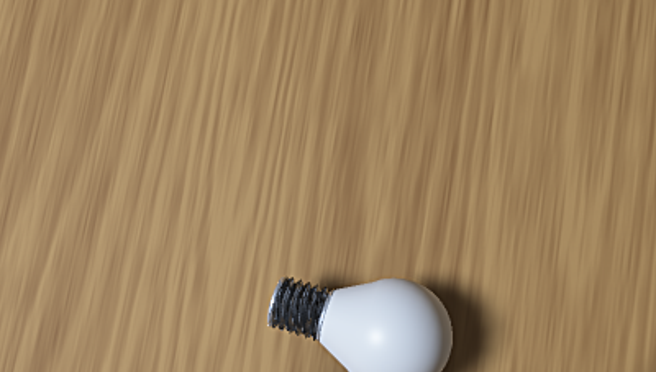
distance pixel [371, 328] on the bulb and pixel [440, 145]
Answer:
0.06 m
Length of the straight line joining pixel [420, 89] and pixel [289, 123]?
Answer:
0.038 m
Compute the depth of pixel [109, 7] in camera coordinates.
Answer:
0.209 m
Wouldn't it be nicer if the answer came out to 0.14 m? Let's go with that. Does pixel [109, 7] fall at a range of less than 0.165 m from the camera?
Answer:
nope
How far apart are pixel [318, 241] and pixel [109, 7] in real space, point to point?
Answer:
0.098 m
